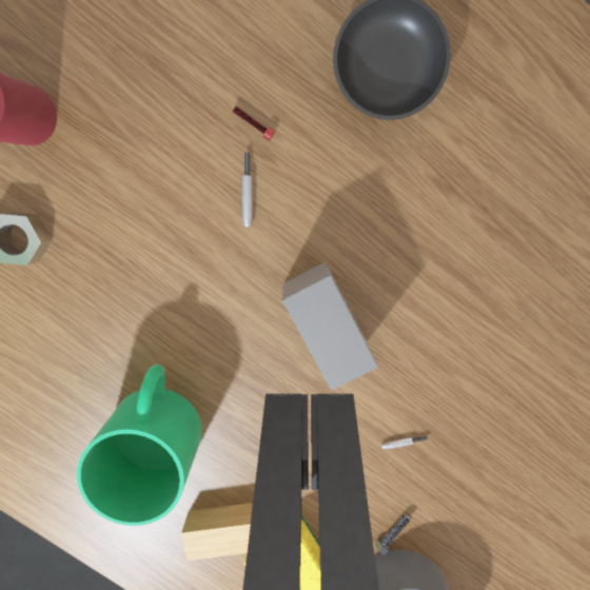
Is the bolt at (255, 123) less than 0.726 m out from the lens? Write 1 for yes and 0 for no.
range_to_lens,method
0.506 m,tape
1

